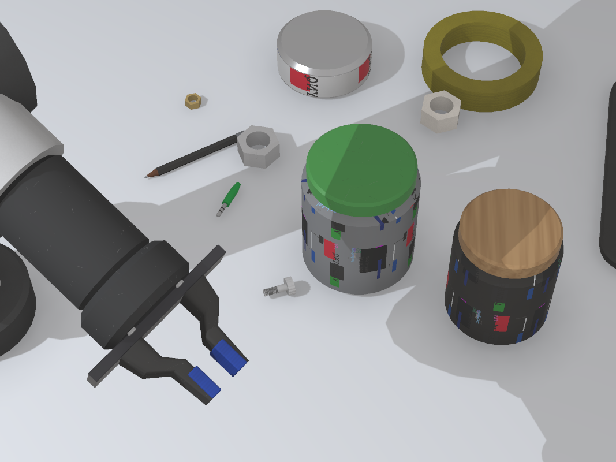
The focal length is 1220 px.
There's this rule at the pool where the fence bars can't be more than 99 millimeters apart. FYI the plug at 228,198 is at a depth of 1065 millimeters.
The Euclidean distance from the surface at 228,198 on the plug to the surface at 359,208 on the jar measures 181 millimeters.
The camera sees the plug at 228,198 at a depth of 1065 millimeters.
